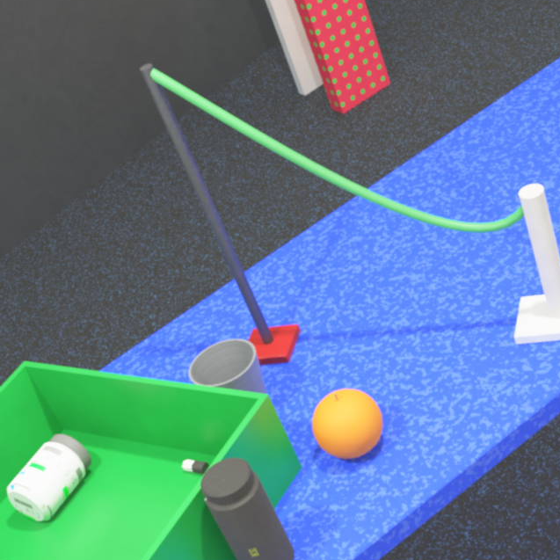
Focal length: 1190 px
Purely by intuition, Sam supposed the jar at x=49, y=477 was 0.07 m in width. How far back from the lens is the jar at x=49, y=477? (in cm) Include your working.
Real size ≈ 6.3 cm
Opposite edges: (30, 461), (69, 493)
Apparent size = √((69 - 30)² + (493 - 461)²) = 50 px
Depth = focal length · real size / apparent size = 1190 · 6.3 / 50 = 149.9 cm
